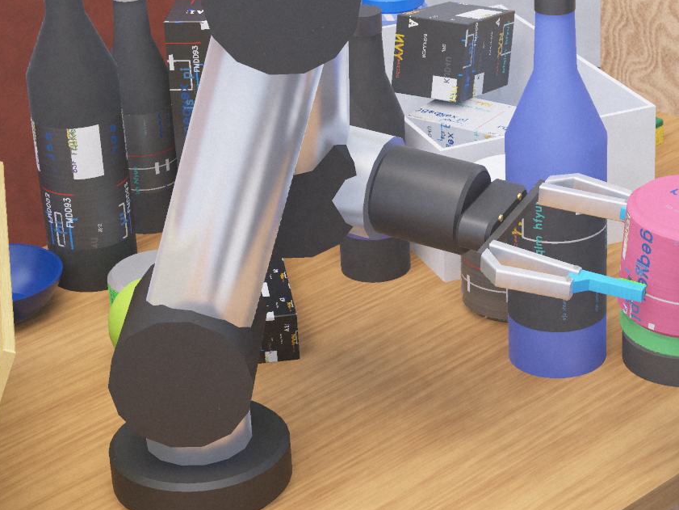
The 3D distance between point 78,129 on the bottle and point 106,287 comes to 0.15 m.
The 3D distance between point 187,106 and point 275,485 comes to 0.45 m.
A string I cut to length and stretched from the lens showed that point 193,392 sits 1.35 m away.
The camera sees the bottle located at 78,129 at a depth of 1.65 m.
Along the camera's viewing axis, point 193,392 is 1.35 m out.
